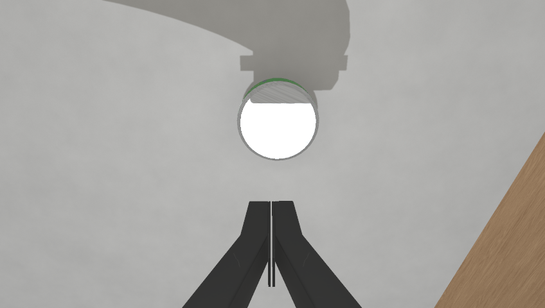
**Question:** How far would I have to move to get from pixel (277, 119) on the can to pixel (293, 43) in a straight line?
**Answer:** about 8.2 centimeters

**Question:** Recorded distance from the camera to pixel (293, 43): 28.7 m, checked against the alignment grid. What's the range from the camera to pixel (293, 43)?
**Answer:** About 28.7 centimeters, going by the photo. Is 28.7 m a typo?

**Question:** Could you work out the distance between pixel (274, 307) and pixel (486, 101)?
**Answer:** about 39.9 centimeters

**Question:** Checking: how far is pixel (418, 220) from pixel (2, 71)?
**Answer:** about 52 centimeters

